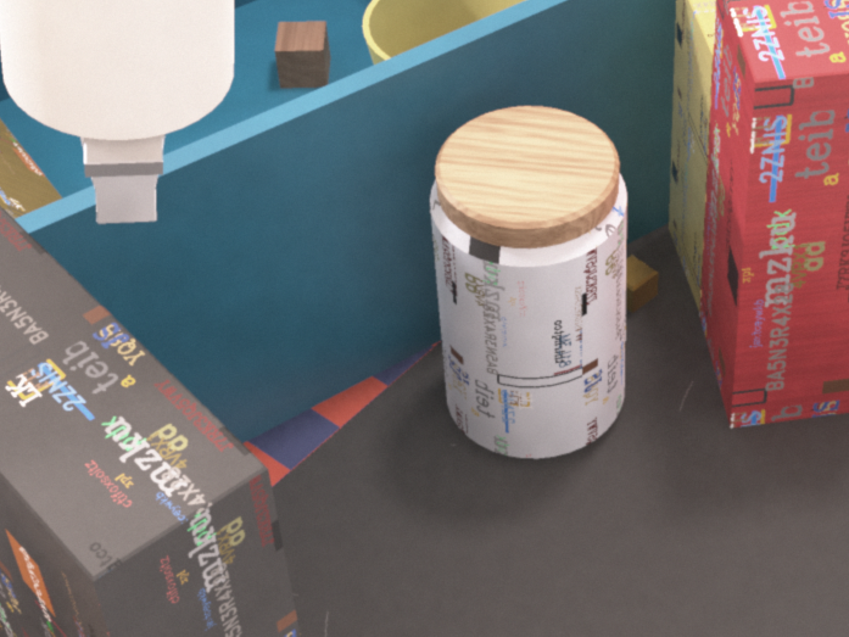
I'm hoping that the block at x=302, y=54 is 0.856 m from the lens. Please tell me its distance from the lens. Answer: 1.014 m
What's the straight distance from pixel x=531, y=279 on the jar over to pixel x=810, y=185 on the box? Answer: 0.121 m
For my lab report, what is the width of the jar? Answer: 0.079 m
